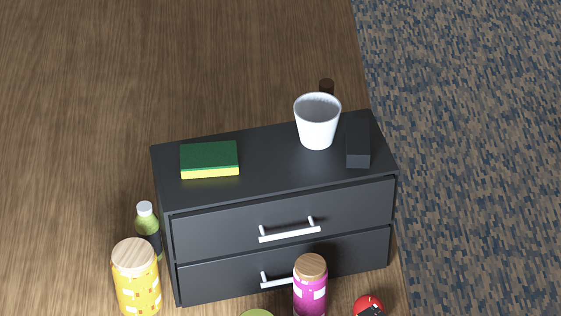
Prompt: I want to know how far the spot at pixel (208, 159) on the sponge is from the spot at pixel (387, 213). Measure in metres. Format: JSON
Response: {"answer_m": 0.35}

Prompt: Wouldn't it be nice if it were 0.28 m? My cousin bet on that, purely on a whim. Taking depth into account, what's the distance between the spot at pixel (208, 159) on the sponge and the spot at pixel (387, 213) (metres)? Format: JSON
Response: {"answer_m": 0.35}

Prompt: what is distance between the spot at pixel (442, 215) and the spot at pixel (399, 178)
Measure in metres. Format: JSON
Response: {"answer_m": 0.22}

